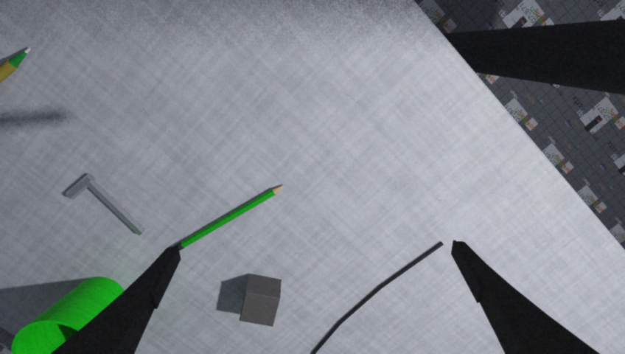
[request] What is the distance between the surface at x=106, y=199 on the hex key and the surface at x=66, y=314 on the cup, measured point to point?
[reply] 104 millimeters
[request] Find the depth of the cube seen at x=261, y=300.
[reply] 384 millimeters
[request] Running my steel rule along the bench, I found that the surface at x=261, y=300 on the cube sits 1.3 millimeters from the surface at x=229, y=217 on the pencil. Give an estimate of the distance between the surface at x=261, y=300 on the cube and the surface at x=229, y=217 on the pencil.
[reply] That 1.3 millimeters doesn't fit this picture. I'd estimate 86 millimeters.
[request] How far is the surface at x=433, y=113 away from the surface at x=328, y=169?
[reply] 111 millimeters
